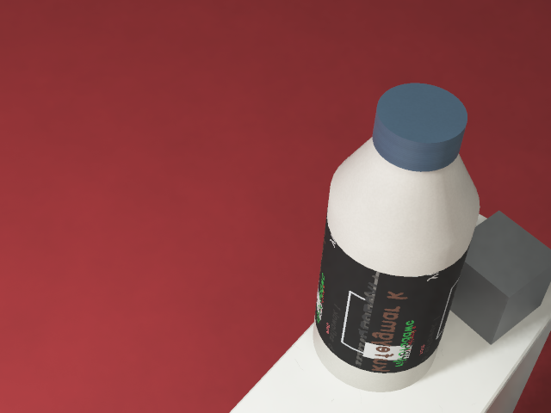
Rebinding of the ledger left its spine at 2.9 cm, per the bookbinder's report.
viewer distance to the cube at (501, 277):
37.1 cm
